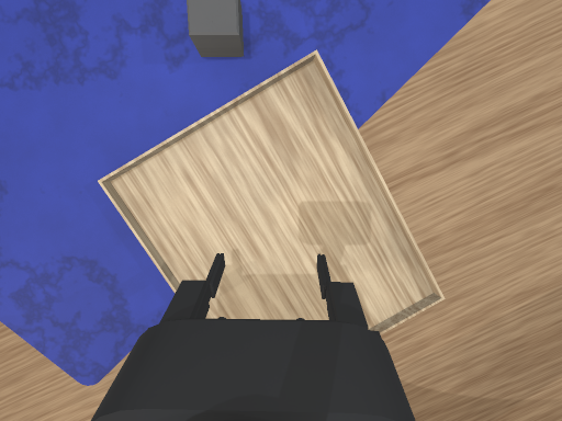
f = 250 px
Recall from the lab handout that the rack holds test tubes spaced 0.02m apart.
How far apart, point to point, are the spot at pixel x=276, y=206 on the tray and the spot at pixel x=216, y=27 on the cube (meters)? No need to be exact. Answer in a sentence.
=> It comes to 0.13m.
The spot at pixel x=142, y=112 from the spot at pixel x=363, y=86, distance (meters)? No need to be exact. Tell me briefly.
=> Close to 0.18m.
